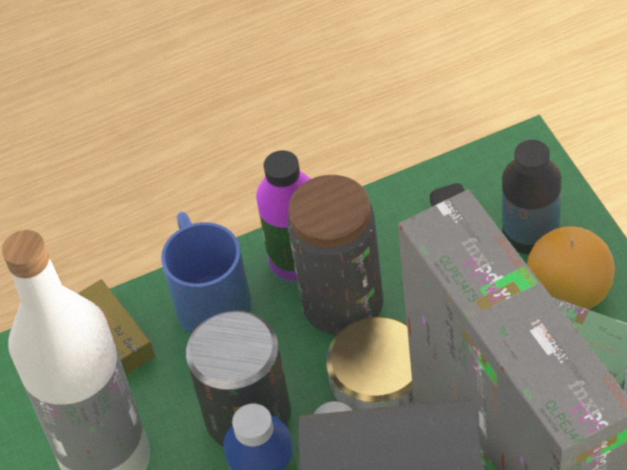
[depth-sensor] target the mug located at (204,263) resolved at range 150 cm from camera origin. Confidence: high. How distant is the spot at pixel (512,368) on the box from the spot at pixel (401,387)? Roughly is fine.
It comes to 29 cm.
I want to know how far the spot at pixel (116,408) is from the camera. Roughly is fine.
132 cm.
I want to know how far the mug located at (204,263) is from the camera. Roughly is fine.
150 cm.
